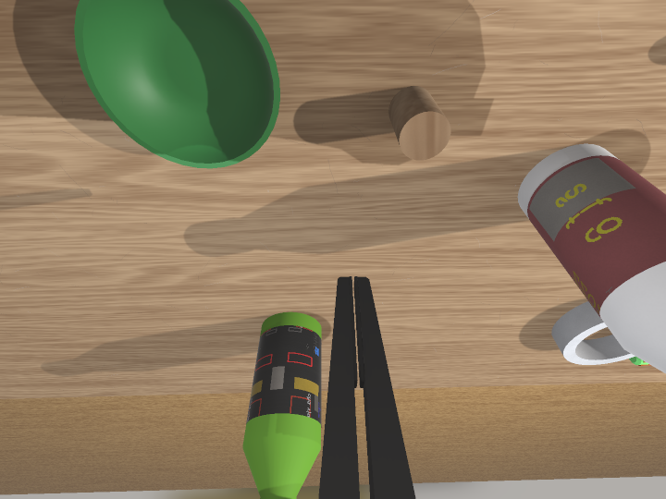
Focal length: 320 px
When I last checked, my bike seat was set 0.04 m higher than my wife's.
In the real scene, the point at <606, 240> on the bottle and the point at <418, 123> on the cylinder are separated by 0.11 m, point to point.
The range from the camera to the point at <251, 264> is 0.27 m.
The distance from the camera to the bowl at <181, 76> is 0.17 m.
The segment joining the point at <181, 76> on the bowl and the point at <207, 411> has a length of 2.42 m.
